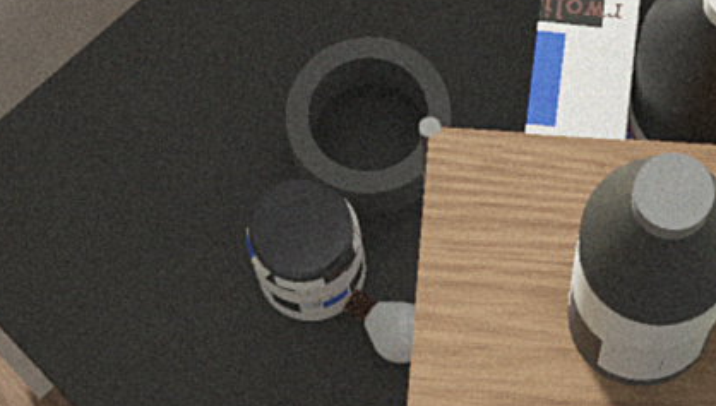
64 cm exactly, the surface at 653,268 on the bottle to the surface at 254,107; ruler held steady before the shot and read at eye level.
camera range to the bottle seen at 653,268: 86 cm.
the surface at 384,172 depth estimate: 140 cm.
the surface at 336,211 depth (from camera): 133 cm.
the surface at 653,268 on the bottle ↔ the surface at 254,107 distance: 64 cm.
